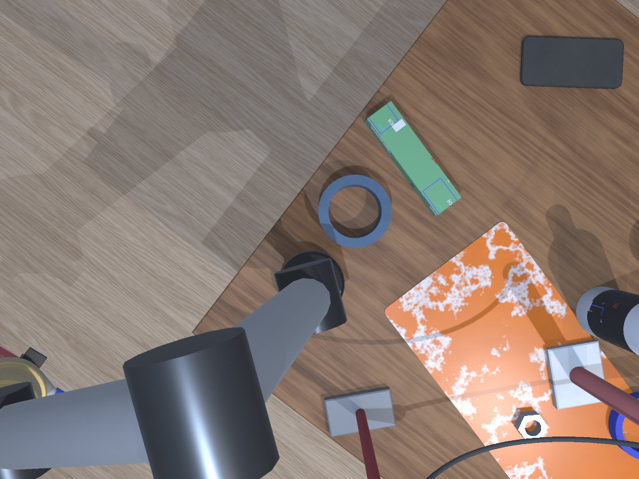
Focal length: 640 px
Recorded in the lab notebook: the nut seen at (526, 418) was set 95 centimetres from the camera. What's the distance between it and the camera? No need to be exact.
95 centimetres.

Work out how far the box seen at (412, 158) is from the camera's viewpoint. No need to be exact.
~92 centimetres.

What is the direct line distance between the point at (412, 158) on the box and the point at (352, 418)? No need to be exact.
~39 centimetres.

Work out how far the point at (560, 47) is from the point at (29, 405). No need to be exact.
~84 centimetres.

